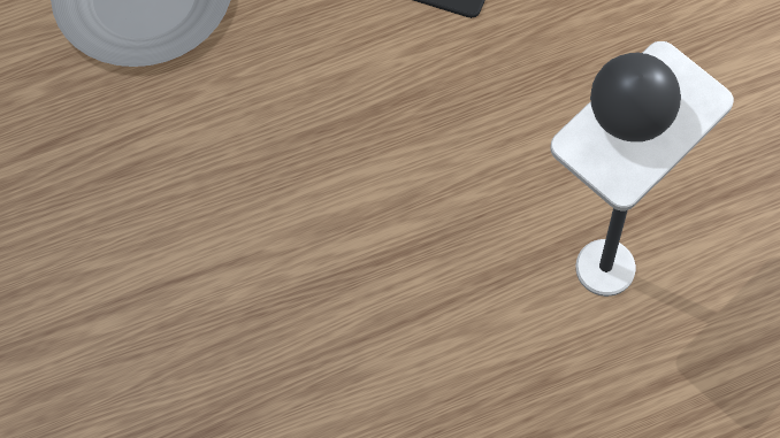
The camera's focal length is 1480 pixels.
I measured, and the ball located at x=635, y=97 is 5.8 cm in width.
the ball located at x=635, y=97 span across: 5.8 cm.
